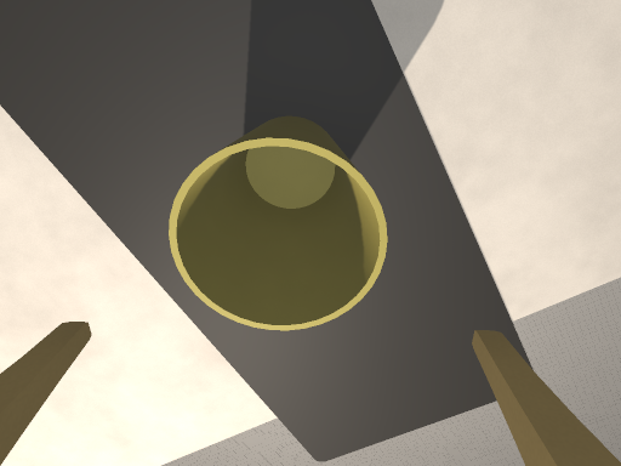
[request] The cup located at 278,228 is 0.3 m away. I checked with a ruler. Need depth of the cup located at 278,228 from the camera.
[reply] 0.3 m.
